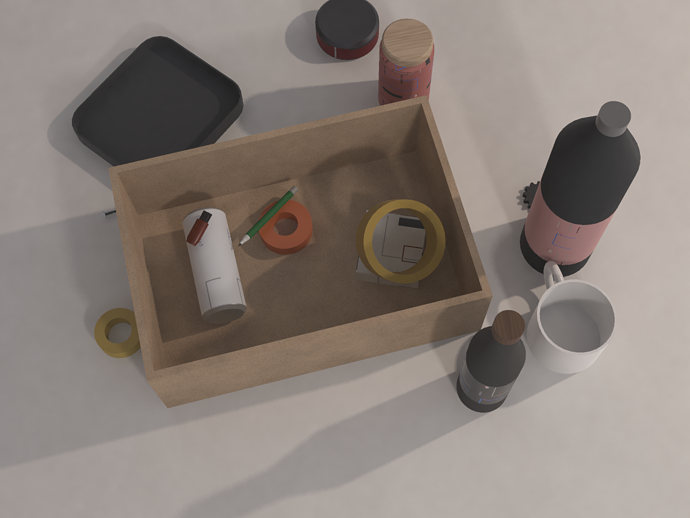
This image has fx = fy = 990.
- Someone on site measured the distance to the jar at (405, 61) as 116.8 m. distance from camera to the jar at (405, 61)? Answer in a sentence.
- I think there's been a mix-up: it looks like 116.8 cm, not 116.8 m.
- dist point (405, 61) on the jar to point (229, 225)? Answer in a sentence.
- The distance is about 29.6 cm.
